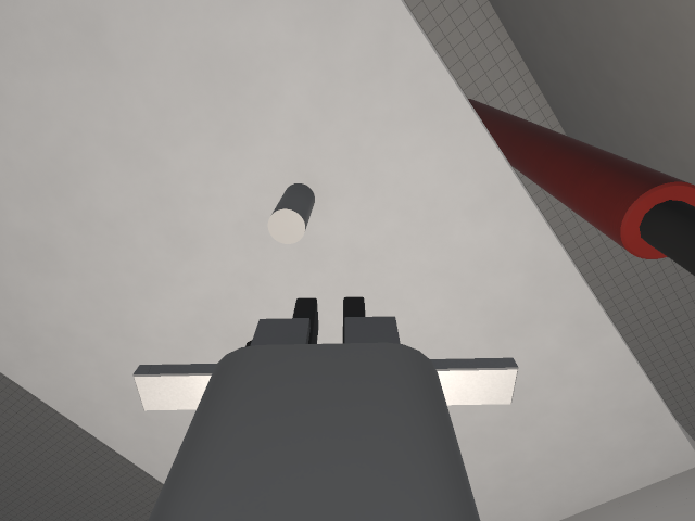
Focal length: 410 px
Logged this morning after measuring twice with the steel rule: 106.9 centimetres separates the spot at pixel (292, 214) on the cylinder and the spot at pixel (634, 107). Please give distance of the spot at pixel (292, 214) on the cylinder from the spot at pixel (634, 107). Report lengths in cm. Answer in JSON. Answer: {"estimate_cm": 106.9}
